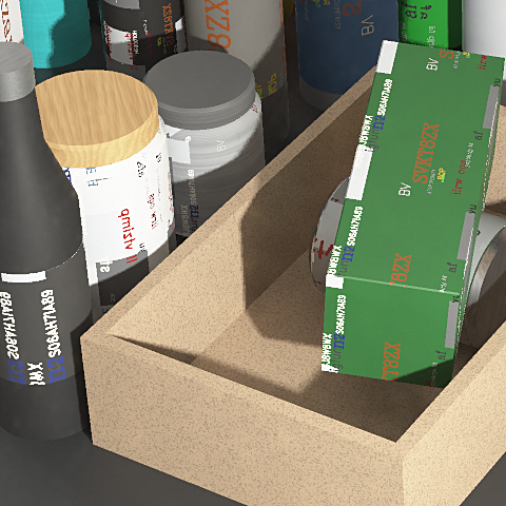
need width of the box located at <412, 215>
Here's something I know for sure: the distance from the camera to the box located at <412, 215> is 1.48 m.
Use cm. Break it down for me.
Depth ≈ 148.0 cm (given)
Edges: (344, 201), (478, 226)
Size in pixels = √((478 − 344)² + (226 − 201)²) = 136 px
Focal length ≈ 2790 px
Real size = depth × size in pixels ÷ focal length = 148.0 × 136 ÷ 2790 = 7.2 cm
